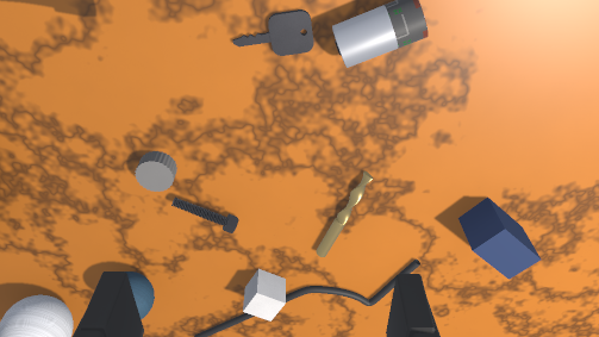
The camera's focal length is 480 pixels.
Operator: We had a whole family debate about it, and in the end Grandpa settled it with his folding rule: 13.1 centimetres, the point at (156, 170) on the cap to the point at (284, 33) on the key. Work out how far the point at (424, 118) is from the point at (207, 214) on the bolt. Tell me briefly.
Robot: It comes to 17.4 centimetres.
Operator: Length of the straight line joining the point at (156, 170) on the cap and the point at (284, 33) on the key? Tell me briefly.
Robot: No need to estimate: it's 13.1 centimetres.
